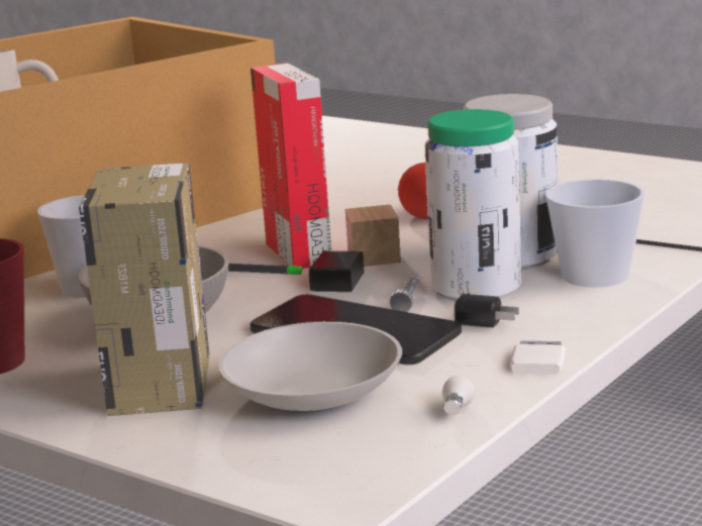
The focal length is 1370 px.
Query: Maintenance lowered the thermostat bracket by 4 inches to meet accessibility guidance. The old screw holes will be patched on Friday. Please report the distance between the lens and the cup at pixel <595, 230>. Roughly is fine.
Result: 45 inches.
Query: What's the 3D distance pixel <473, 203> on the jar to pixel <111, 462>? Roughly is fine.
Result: 14 inches.
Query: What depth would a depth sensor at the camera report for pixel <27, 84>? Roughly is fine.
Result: 59 inches.
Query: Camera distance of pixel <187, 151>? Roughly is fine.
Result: 54 inches.
